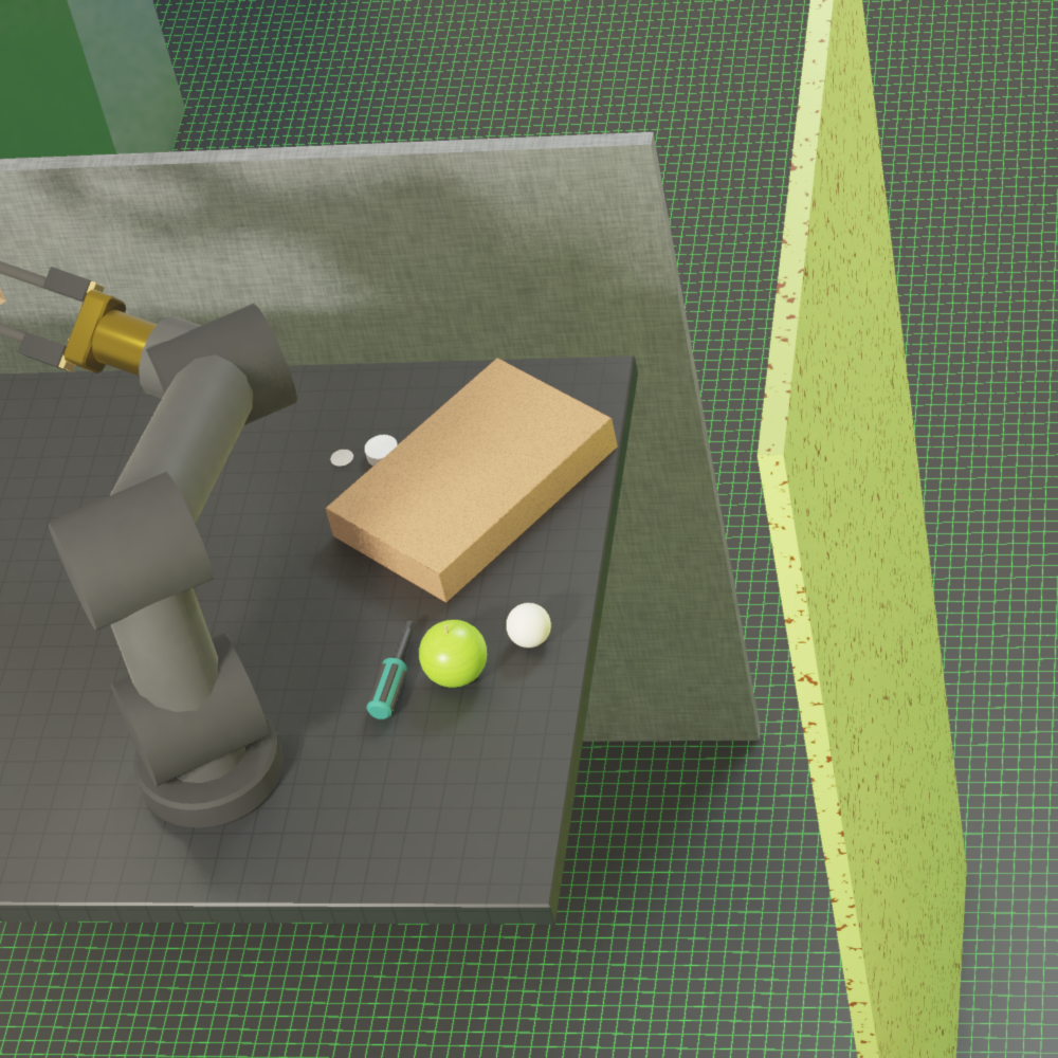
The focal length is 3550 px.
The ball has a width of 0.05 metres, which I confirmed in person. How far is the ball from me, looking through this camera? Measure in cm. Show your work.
Real span = 5.0 cm (as stated)
Opposite edges: (507, 625), (550, 625)
Span in pixels = 550 - 507 = 43 px
Depth = focal length · real span / span in pixels = 3550 · 5.0 / 43 = 412.8 cm
